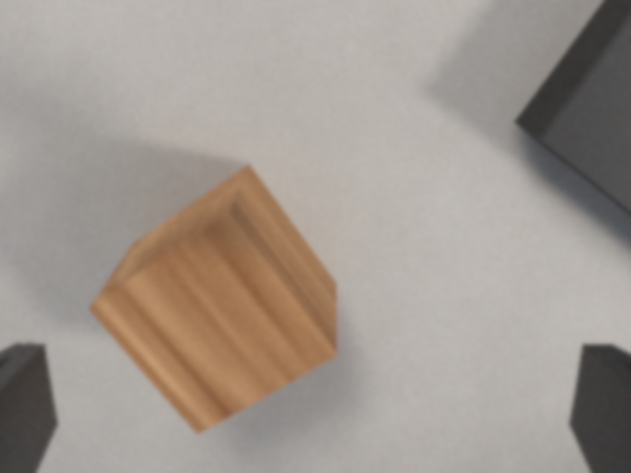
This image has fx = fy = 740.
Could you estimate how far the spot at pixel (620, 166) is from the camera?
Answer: 0.159 meters.
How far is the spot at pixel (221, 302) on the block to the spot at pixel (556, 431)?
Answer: 0.118 meters.
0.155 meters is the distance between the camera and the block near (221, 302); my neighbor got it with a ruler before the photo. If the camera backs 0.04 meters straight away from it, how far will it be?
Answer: 0.195 meters.
